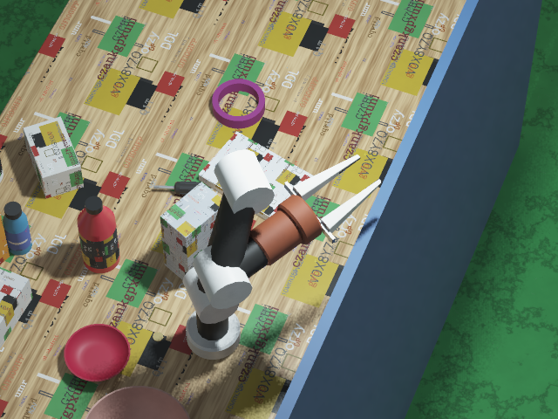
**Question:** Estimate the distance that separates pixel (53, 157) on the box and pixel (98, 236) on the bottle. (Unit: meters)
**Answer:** approx 0.23m

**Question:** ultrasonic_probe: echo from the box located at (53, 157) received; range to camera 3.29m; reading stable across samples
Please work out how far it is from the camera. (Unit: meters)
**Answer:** The stated value is 3.29m.

